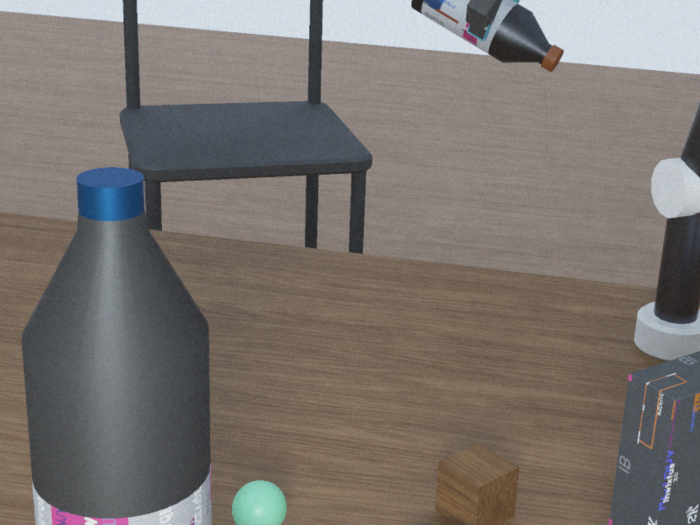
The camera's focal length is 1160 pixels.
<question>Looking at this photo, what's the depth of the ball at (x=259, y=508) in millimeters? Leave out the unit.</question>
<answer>788</answer>
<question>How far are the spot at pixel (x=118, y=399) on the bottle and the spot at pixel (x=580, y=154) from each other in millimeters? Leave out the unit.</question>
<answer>3406</answer>
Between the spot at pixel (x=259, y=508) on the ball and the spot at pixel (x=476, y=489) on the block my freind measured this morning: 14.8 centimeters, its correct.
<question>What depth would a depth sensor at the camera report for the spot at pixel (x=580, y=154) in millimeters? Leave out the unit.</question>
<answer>3798</answer>
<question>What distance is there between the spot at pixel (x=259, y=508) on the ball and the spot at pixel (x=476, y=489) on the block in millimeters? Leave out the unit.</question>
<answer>148</answer>
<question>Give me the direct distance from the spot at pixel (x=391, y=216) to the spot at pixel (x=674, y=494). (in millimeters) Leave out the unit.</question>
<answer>2541</answer>
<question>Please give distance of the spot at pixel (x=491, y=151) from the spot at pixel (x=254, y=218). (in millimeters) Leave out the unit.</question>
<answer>998</answer>
